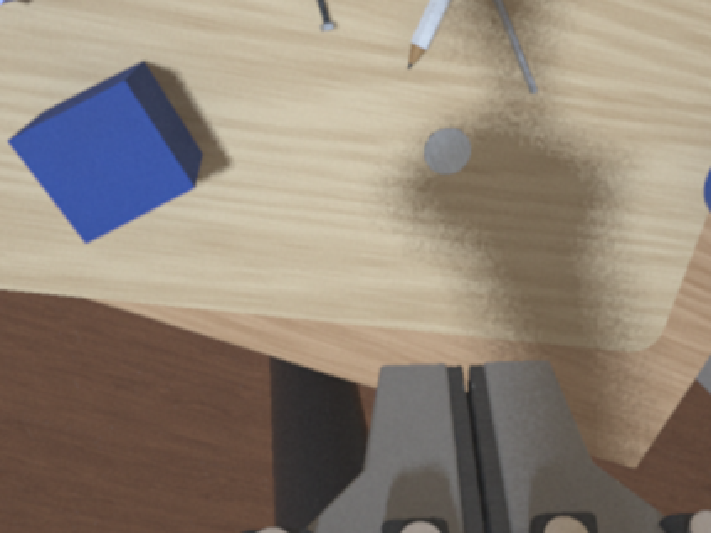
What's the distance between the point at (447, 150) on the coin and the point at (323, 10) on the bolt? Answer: approximately 90 mm
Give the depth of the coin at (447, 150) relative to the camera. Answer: approximately 342 mm
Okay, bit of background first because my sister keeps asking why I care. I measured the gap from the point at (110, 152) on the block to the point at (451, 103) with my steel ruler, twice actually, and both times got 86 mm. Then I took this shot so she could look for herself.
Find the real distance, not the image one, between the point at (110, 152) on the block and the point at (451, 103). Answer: 86 mm
